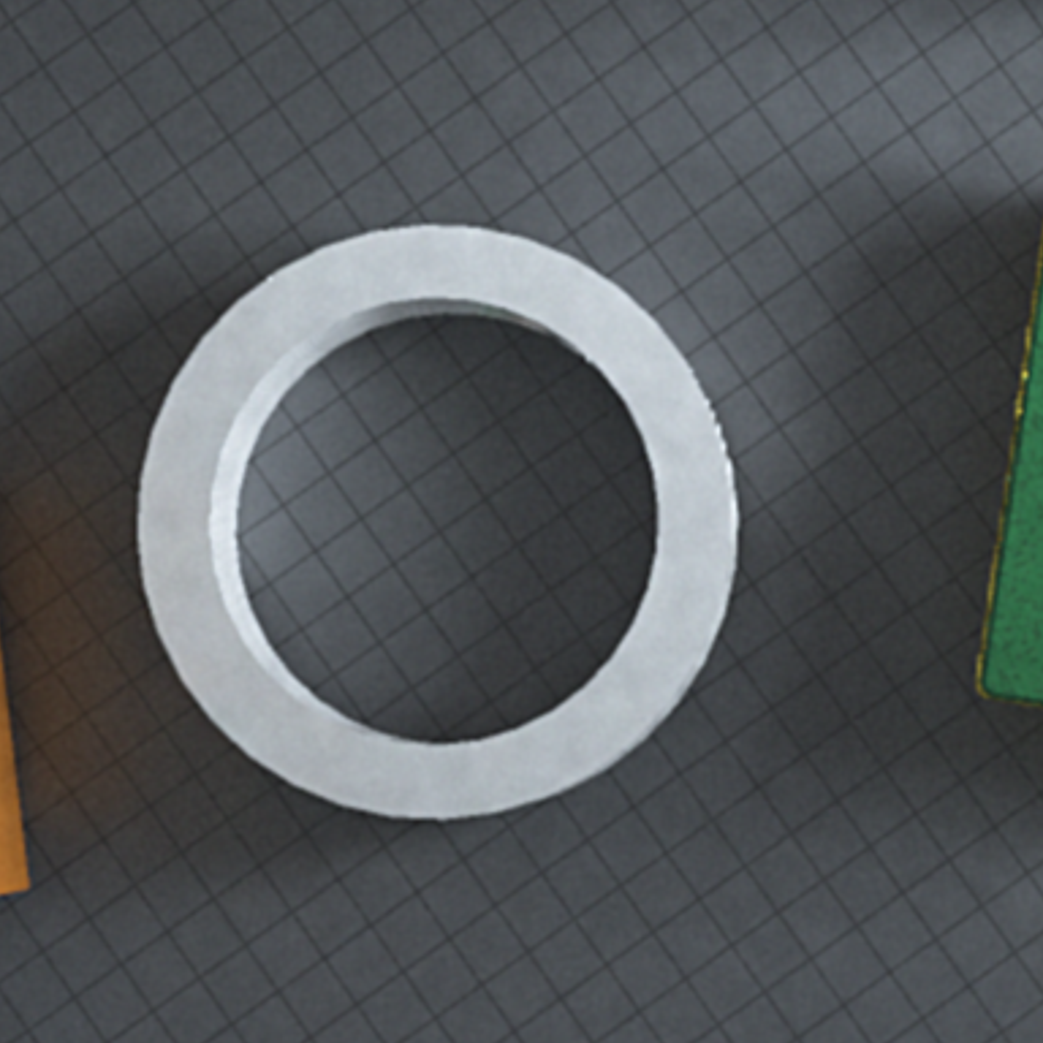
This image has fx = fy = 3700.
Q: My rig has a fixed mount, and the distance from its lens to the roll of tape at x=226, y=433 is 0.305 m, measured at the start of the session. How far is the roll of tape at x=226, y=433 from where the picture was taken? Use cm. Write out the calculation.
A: Distance from the camera ≈ 30.5 cm (your figure)
There's nothing to calculate: the depth is 30.5 cm.
